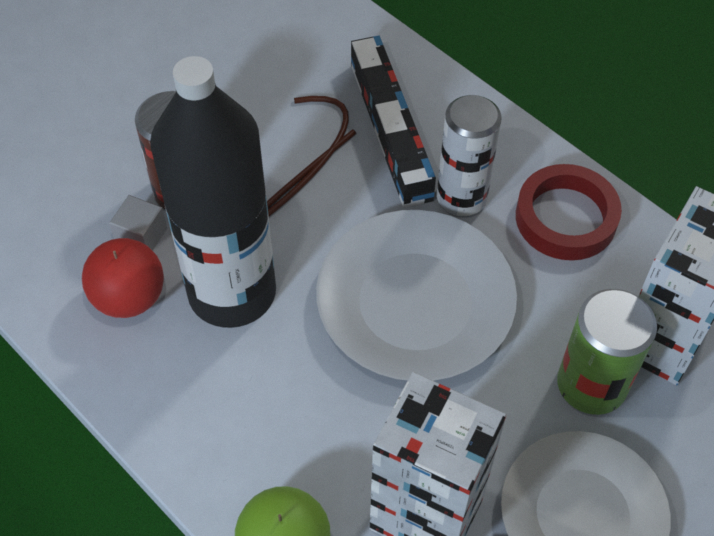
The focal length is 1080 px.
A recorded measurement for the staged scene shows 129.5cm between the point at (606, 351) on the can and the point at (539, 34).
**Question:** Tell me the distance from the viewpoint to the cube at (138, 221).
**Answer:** The range from the camera to the cube at (138, 221) is 81.6cm.

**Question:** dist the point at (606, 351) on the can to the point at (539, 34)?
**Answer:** From the point at (606, 351) on the can to the point at (539, 34) it is 129.5cm.

